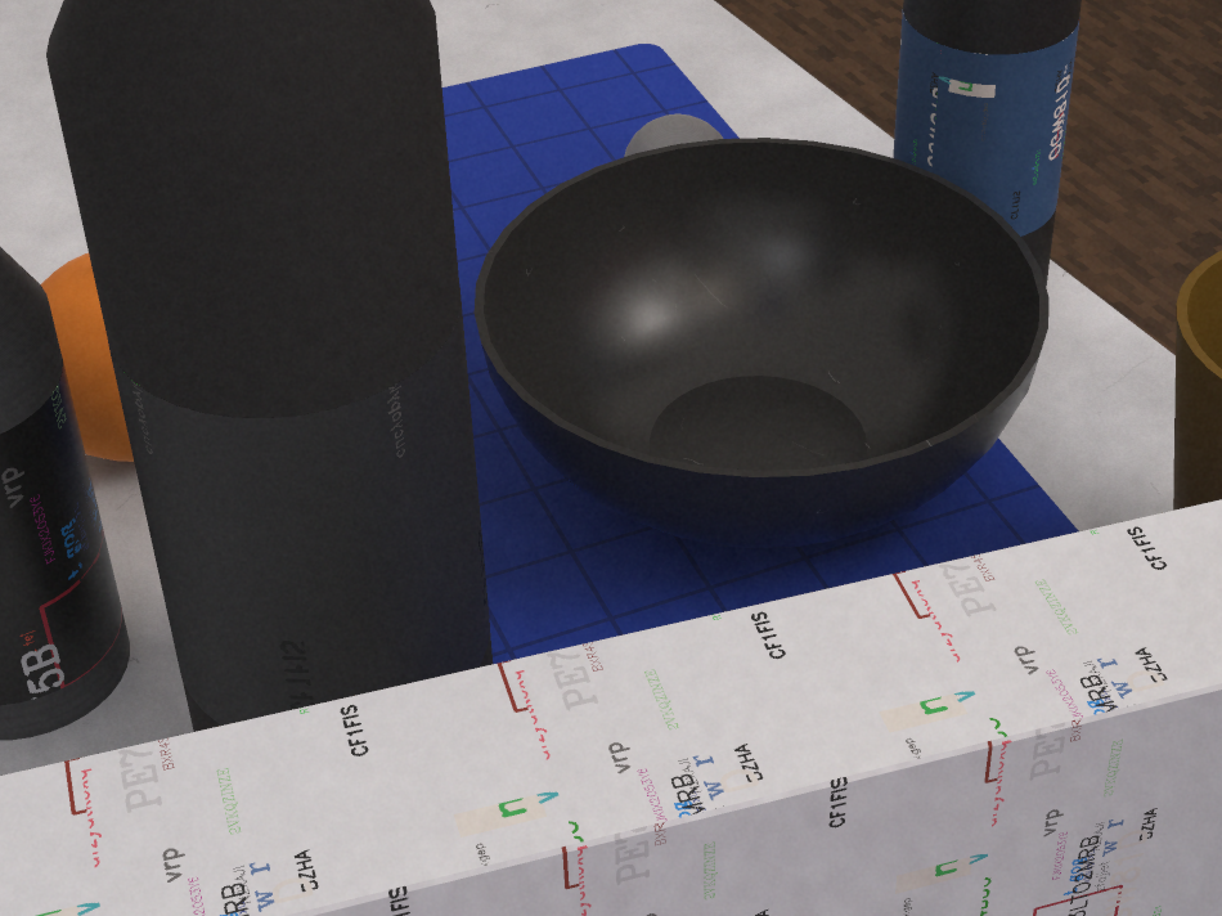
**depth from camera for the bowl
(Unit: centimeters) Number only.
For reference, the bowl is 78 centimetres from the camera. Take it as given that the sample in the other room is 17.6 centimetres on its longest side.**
78

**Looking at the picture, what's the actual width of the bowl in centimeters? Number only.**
17.8

